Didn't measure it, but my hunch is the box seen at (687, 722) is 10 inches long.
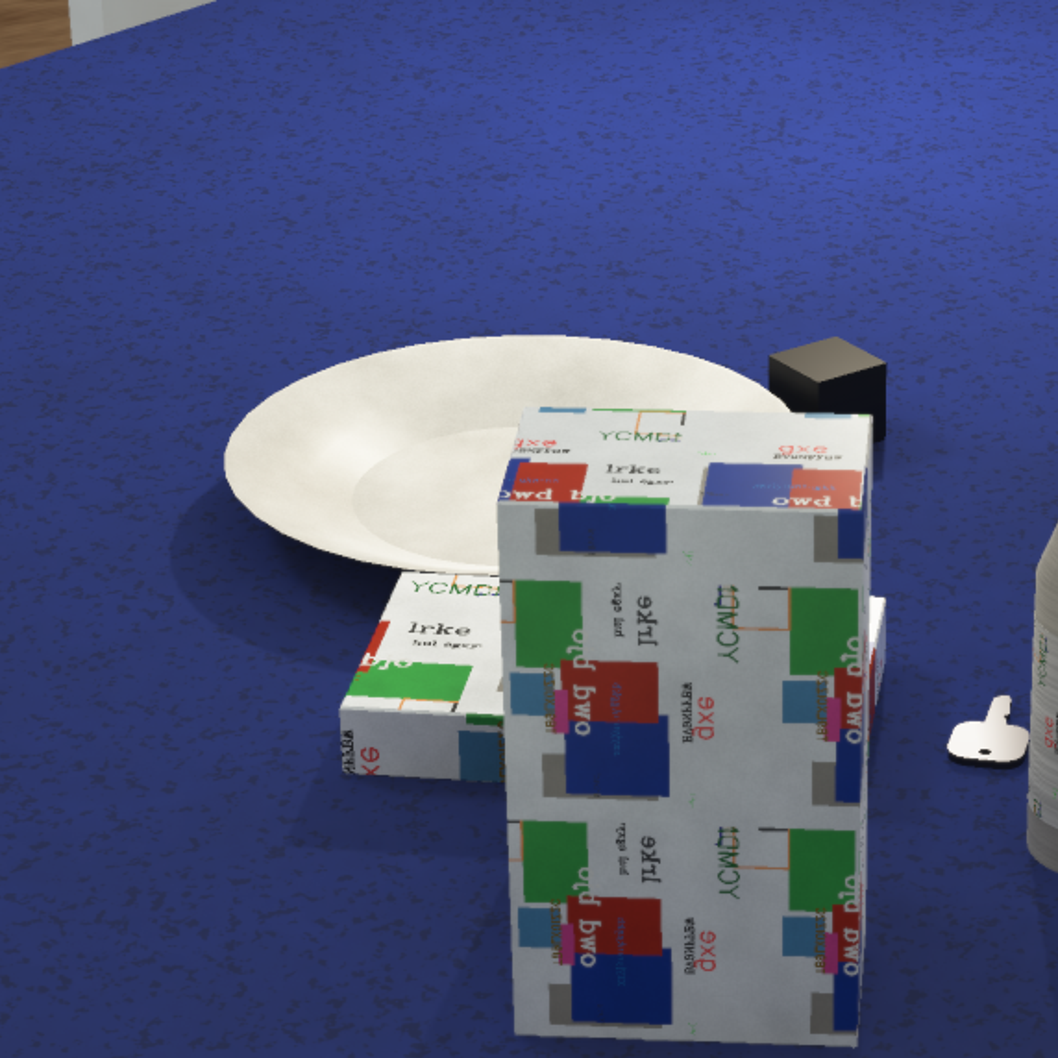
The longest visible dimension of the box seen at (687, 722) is 7 inches.
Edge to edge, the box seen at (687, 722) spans 4 inches.
